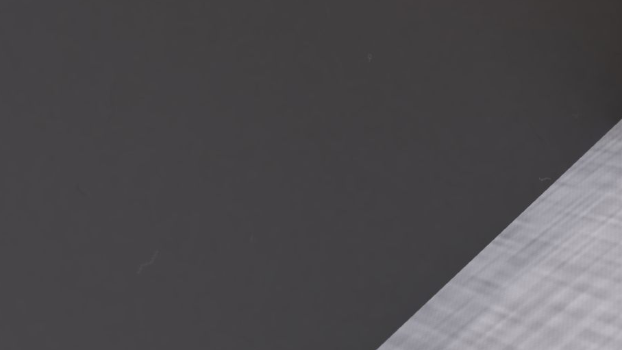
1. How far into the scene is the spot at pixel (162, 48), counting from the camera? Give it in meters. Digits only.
0.187
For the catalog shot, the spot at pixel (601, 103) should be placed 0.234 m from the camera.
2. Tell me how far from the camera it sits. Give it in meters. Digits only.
0.245
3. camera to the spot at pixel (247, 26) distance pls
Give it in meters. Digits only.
0.196
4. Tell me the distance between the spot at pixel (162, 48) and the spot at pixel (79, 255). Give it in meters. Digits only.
0.035
